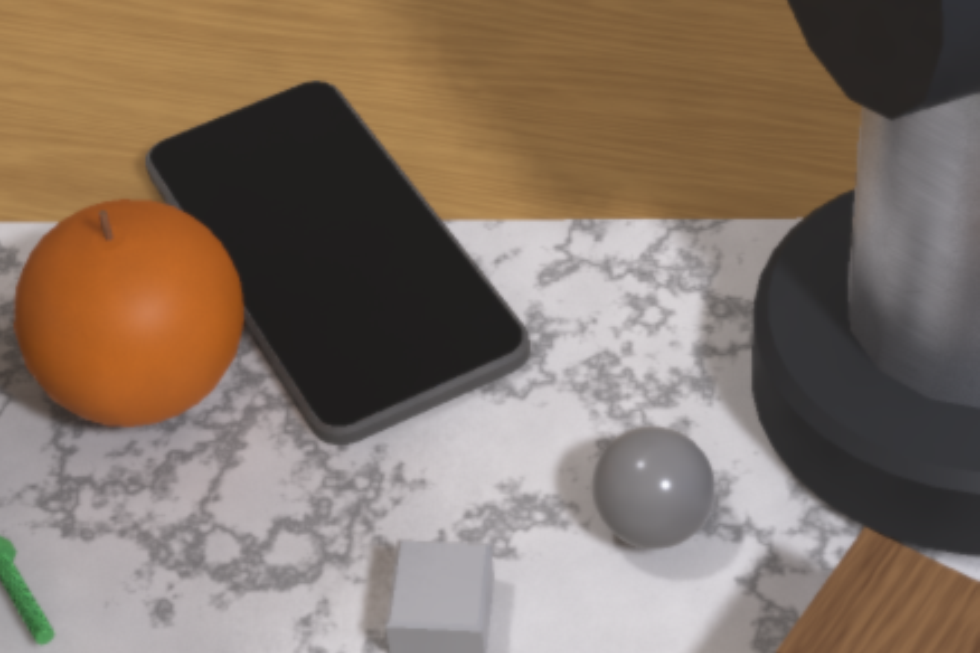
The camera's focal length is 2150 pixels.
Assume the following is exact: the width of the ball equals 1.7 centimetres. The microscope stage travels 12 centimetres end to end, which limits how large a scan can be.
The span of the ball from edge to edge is 1.7 centimetres.
